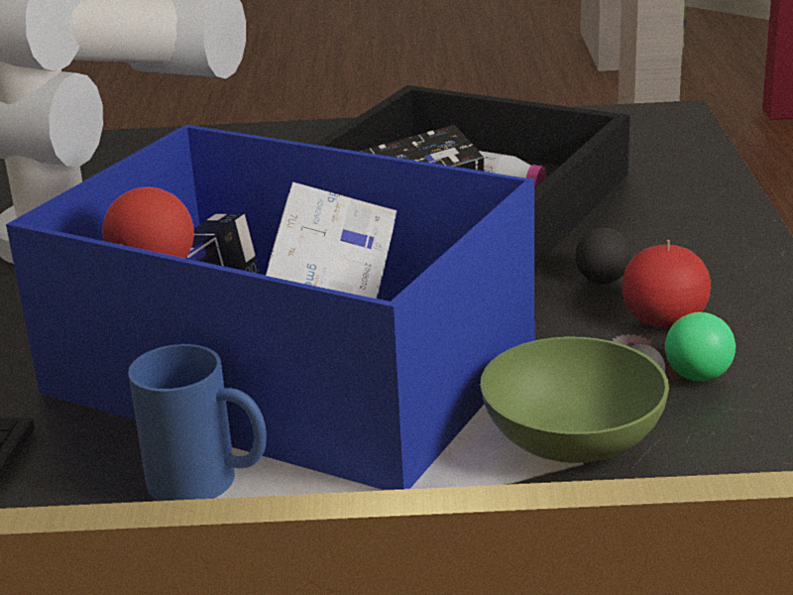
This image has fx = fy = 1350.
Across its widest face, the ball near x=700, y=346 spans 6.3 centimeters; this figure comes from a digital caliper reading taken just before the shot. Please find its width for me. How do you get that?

True size ≈ 6.3 cm (your figure)
No estimate is needed, so the answer is 6.3 cm.
